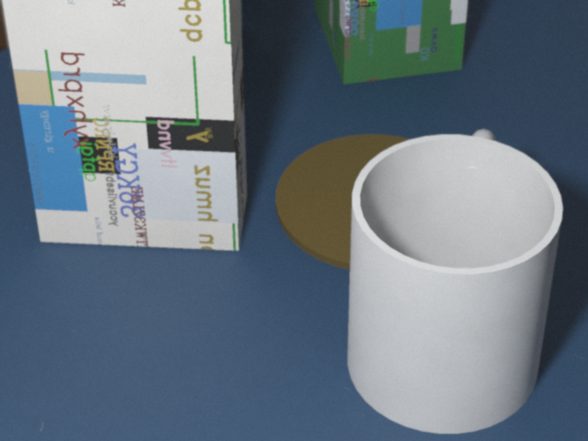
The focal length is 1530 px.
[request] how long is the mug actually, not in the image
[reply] 12.2 centimetres
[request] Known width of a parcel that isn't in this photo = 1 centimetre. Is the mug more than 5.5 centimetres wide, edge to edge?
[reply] yes
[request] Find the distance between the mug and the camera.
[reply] 58.3 centimetres
